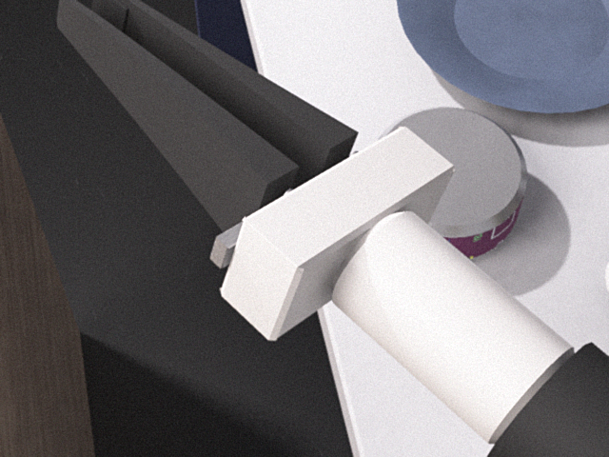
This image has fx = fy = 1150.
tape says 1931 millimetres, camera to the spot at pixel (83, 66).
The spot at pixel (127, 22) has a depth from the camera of 535 millimetres.
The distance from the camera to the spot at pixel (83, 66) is 1931 millimetres.
